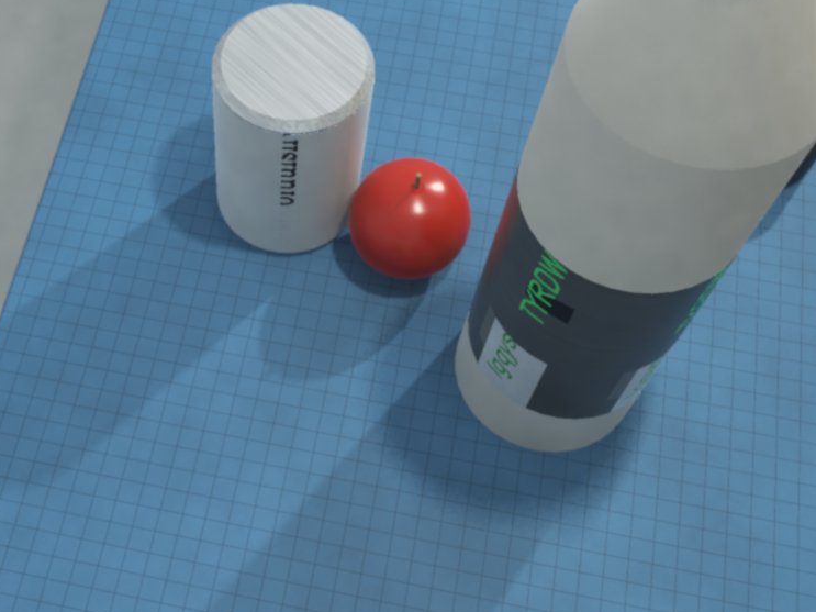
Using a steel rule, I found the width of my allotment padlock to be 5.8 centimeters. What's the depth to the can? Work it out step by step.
Real span ≈ 7.0 cm
Endpoints: (214, 129), (366, 129)
Span in the image = 366 − 214 = 152 px
Focal length ≈ 1210 px
Depth = focal length × real span / span in the image = 1210 × 7.0 / 152 = 55.7 cm
